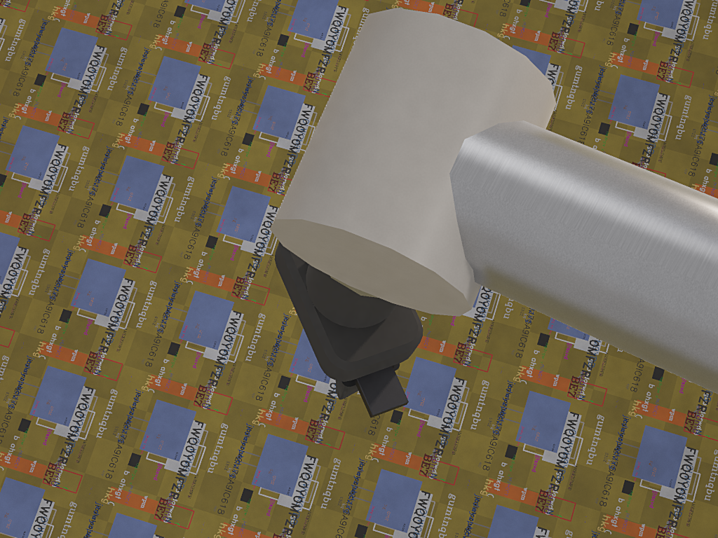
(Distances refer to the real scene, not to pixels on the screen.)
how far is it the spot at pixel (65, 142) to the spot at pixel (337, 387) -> ~48.7 inches
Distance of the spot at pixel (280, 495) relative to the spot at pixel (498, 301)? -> Approximately 15.1 inches.
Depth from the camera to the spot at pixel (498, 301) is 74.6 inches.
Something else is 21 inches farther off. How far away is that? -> That would be 95.6 inches.
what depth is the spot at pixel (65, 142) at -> The depth is 77.9 inches.
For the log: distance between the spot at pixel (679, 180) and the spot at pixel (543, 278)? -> Straight line: 54.7 inches.
